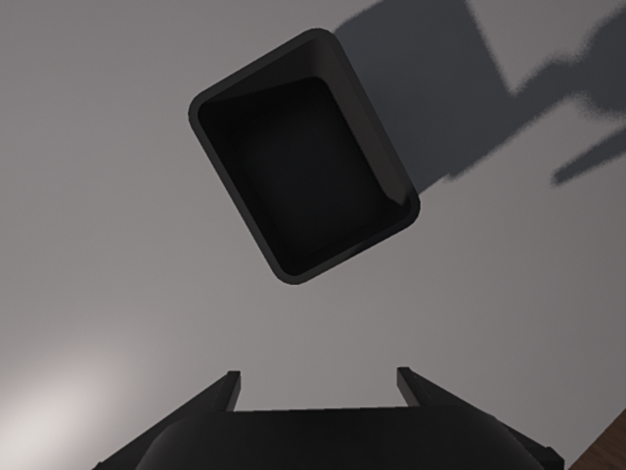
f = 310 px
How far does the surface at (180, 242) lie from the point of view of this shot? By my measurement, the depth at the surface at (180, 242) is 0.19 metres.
0.19 metres
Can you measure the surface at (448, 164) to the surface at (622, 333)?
0.15 metres
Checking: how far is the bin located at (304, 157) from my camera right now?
0.18 metres
